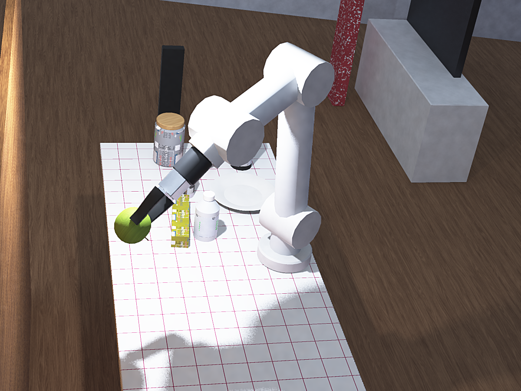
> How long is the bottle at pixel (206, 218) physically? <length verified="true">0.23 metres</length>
0.23 metres.
